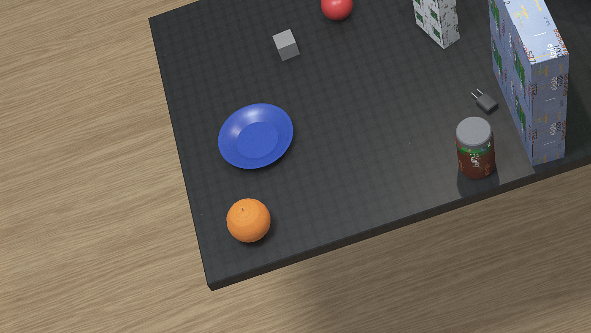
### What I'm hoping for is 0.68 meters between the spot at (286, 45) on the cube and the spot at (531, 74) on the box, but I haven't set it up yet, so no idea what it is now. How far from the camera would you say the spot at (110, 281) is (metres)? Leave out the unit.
2.65

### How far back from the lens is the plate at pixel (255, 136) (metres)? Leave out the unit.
1.75

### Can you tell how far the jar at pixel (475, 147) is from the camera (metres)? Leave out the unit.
1.52

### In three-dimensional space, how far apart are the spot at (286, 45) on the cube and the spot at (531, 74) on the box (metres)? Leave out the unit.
0.58

